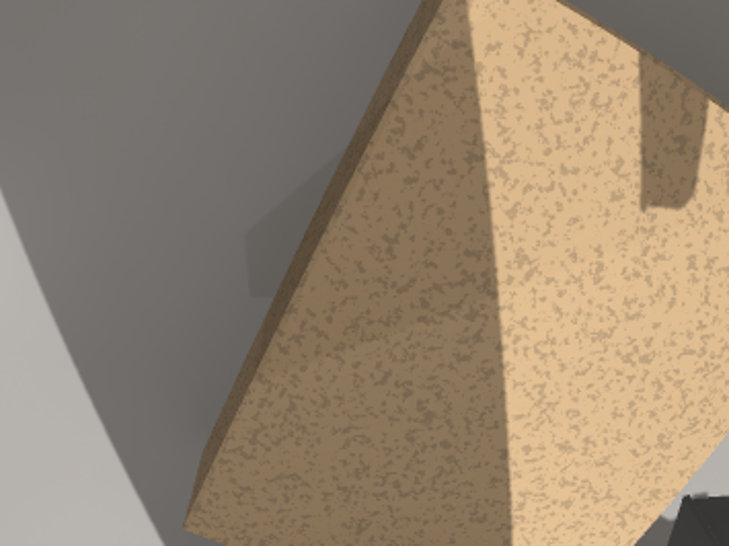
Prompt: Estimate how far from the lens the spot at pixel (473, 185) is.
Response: That's 10.1 cm.

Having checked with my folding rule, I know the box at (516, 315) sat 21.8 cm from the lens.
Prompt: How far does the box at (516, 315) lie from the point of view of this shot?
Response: It's 21.8 cm, as stated.

